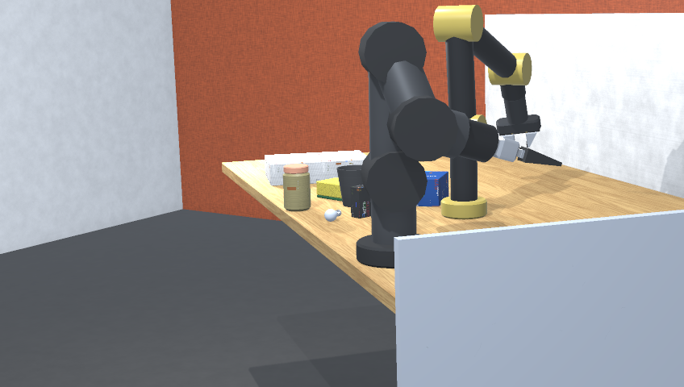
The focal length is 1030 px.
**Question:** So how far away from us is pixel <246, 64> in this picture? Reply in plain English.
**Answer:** About 5.75 meters from the camera.

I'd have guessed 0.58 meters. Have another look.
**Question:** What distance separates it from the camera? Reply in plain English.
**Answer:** 5.75 meters, roughly.

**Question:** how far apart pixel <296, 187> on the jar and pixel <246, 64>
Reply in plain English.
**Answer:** roughly 3.57 meters

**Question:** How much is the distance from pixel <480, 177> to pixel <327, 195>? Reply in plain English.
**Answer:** Looks like 0.46 meters.

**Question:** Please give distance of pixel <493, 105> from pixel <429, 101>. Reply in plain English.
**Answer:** Roughly 1.64 meters in a straight line.

